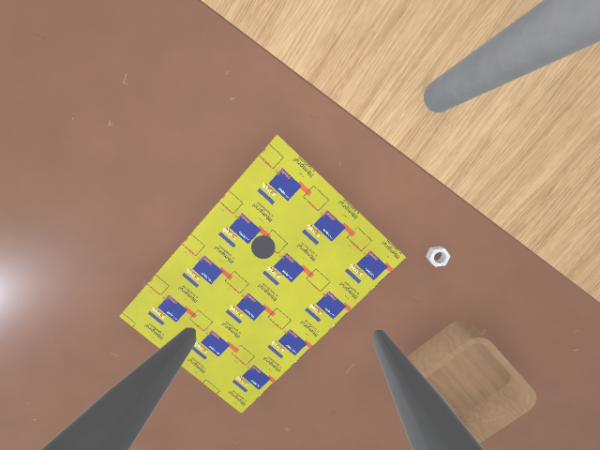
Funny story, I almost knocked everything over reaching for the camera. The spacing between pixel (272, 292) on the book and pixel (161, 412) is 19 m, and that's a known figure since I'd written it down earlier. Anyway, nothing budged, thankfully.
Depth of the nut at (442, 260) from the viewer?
25.3 centimetres.

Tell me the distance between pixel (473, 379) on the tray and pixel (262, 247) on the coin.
24.6 centimetres.

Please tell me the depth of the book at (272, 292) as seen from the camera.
25.4 centimetres.

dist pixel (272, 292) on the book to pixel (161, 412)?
That 19 m doesn't fit this picture. I'd estimate 18.9 centimetres.

